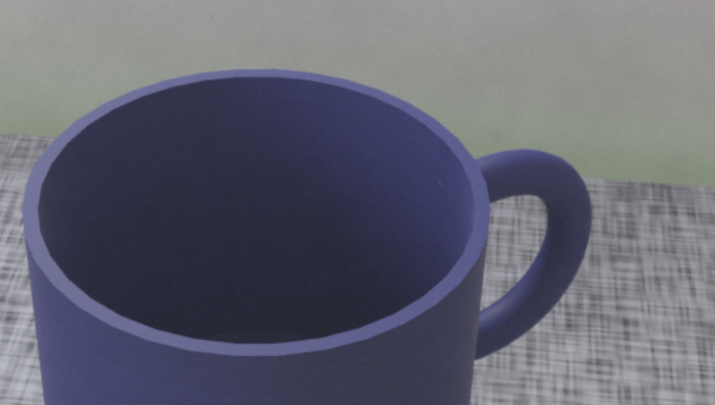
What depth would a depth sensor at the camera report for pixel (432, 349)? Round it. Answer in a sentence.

The camera depth at pixel (432, 349) is 30 centimeters.

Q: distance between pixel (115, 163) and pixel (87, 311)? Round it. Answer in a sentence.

Between pixel (115, 163) and pixel (87, 311), the distance is 6 centimeters.

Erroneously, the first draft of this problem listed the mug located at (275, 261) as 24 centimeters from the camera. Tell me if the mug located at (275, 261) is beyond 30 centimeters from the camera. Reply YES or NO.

YES

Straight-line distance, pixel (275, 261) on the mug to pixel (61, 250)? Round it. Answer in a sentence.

Measured point to point, pixel (275, 261) on the mug and pixel (61, 250) are 6 centimeters apart.

